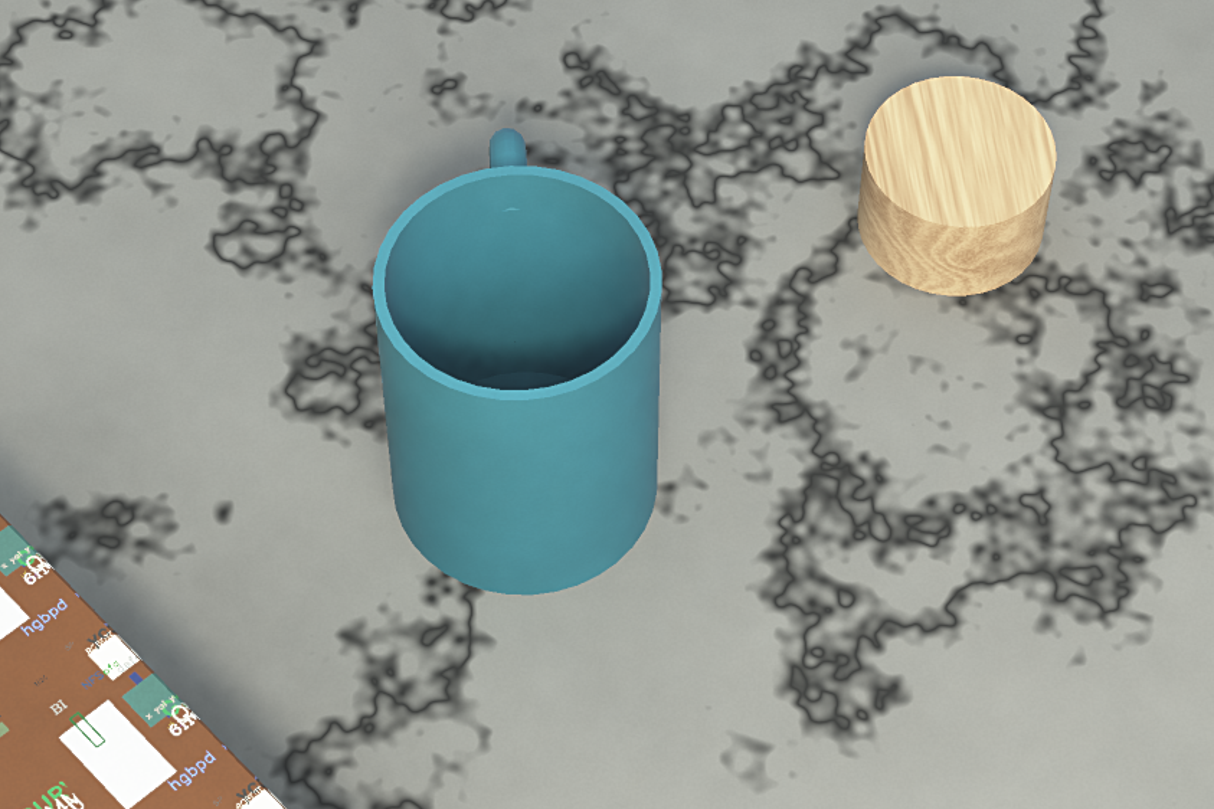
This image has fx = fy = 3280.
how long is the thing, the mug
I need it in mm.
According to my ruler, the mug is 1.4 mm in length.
1.4 mm can't be right. It looks like about 126 mm.

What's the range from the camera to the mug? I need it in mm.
Estimated at 916 mm.

